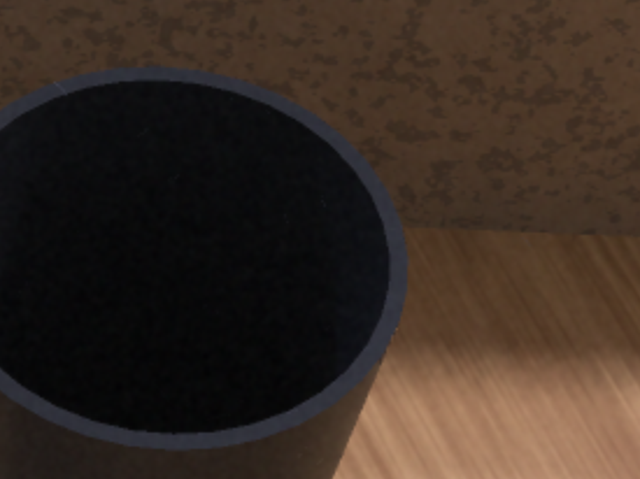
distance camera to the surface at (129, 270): 62.7 cm
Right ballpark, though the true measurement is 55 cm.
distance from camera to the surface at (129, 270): 55 cm
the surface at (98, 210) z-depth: 53.9 cm
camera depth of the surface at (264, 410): 55.9 cm
